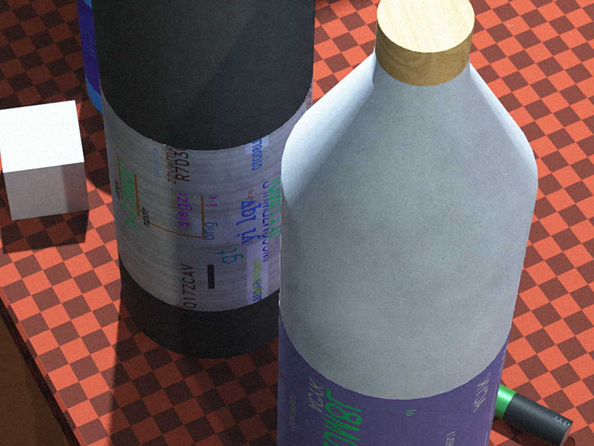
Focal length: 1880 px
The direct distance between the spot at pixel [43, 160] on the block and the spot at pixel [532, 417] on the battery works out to 10.2 inches.
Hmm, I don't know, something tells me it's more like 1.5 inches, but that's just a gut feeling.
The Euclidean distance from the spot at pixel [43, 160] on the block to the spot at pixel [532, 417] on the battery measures 10.2 inches.
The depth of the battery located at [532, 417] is 33 inches.
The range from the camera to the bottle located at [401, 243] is 24.1 inches.
